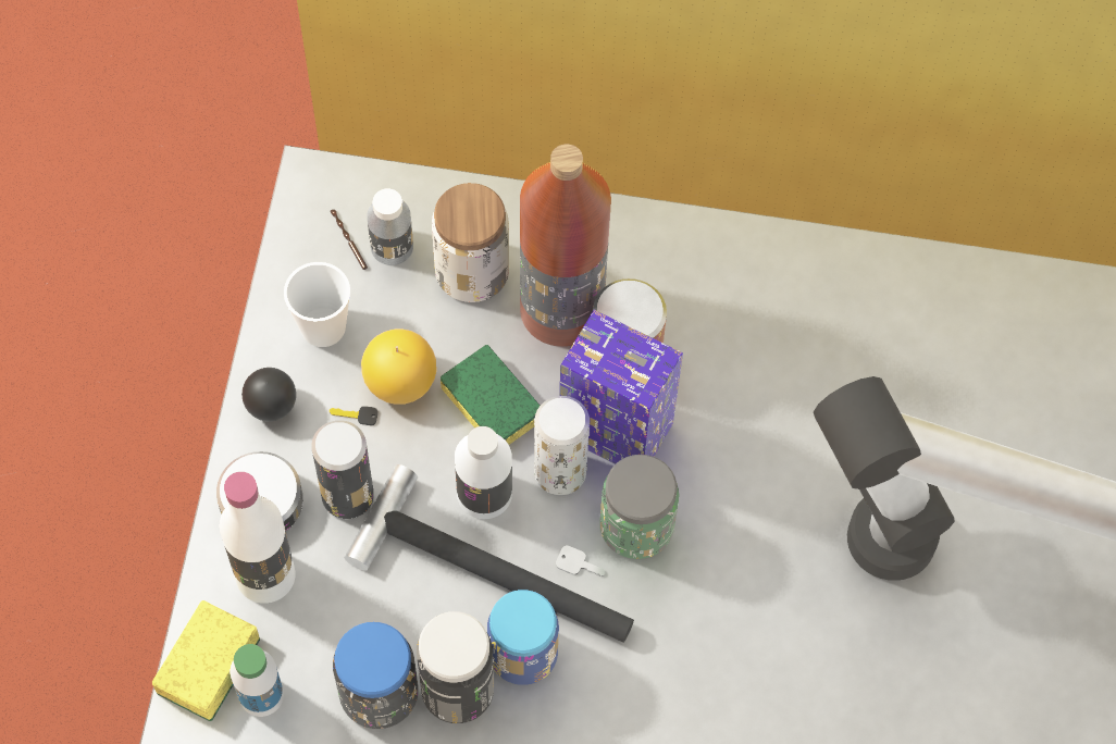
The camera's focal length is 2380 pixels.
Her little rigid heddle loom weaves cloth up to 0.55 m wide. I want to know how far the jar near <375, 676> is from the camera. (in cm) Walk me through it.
Actual span ≈ 7.4 cm
Endpoints: (336, 681), (414, 668)
Apparent span = √((414 − 336)² + (681 − 668)²) = 79 px
Depth = focal length × actual span / apparent span = 2380 × 7.4 / 79 = 222.9 cm
